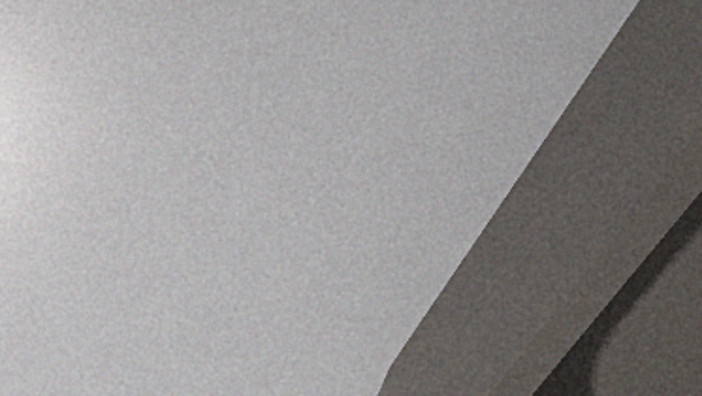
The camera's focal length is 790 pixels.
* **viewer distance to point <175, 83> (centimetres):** 18.1
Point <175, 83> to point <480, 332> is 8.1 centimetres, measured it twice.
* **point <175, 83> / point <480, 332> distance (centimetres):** 8.1
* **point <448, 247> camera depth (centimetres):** 18.3
